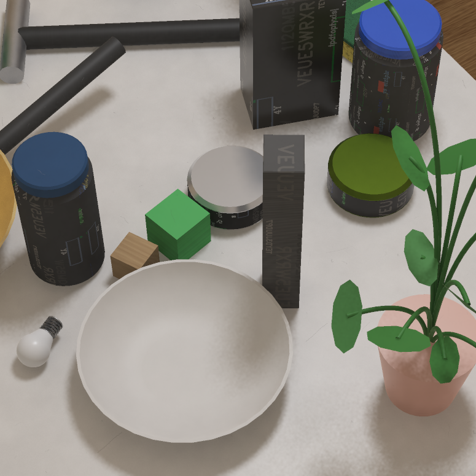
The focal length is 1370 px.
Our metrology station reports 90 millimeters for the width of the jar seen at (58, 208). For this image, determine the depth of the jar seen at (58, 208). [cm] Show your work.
Physical span = 9.0 cm, as given
Endpoints: (19, 215), (97, 202)
Apparent span = sqrt((97 - 19)^2 + (215 - 202)^2) = 79 px
Depth = focal length * physical span / apparent span = 1370 * 9.0 / 79 = 156.1 cm
